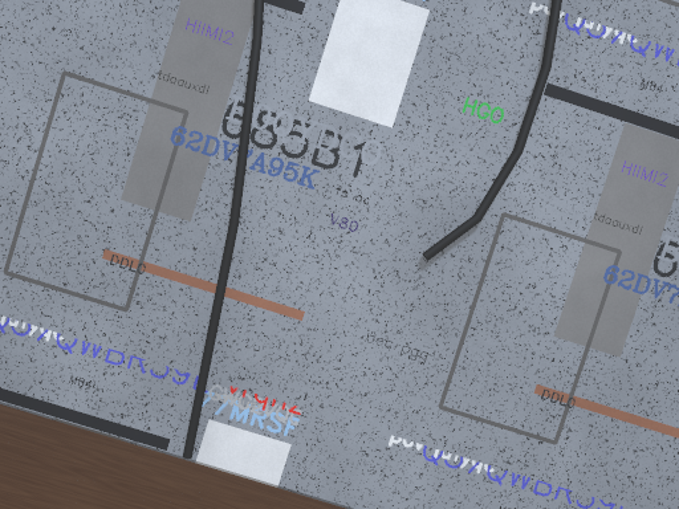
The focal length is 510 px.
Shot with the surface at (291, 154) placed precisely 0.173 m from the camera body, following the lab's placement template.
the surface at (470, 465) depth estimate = 0.178 m.
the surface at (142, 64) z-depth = 0.171 m.
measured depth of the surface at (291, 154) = 0.173 m.
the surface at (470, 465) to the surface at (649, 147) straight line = 0.126 m.
